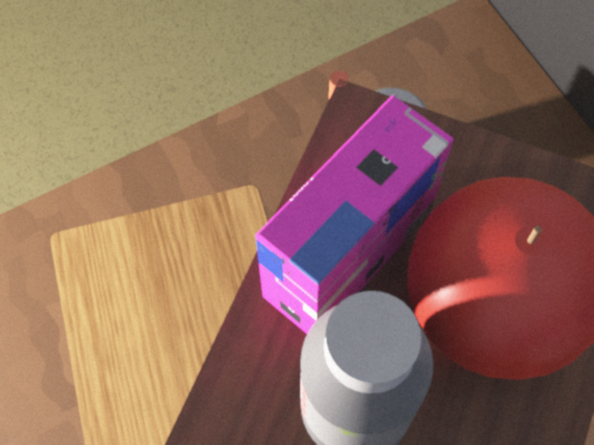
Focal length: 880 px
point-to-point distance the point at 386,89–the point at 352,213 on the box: 50.8 centimeters.
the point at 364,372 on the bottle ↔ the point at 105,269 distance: 63.7 centimeters.
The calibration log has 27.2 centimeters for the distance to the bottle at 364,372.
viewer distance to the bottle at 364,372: 27.2 centimeters.
